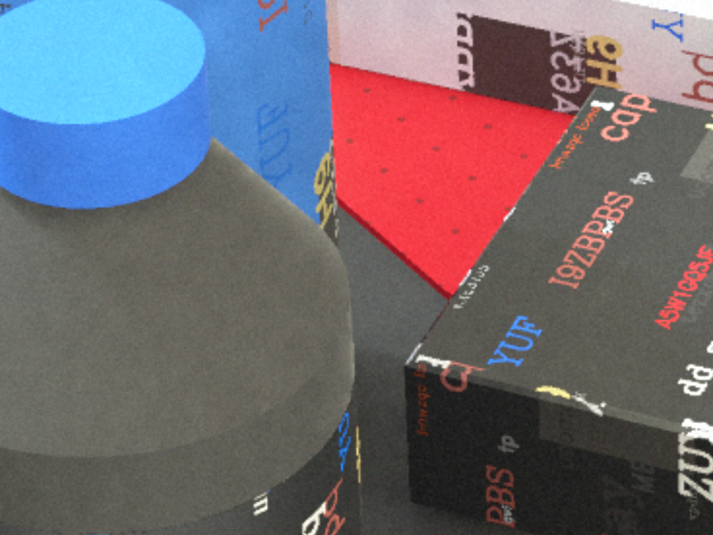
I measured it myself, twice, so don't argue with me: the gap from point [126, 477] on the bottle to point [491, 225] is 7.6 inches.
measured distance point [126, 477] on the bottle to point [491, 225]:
7.6 inches
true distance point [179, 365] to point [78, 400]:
0.5 inches
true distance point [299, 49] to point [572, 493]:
3.3 inches
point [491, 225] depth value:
29.7 inches
